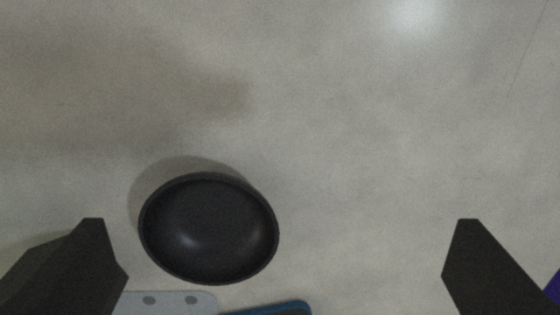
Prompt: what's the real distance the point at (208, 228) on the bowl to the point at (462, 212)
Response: That's roughly 18.4 centimeters.

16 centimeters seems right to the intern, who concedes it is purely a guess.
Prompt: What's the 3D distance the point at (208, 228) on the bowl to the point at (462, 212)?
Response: About 18.4 centimeters, straight-line.

